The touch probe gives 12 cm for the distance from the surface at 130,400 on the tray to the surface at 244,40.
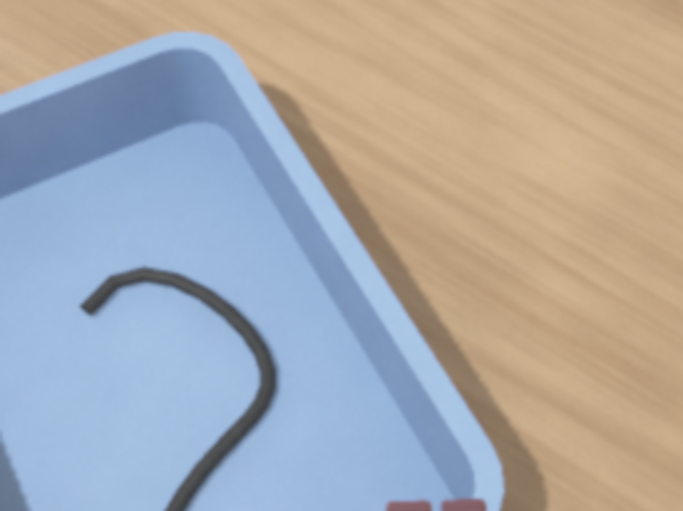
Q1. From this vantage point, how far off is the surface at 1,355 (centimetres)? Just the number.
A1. 27.9

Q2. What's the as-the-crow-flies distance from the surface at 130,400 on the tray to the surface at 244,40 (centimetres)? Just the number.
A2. 12

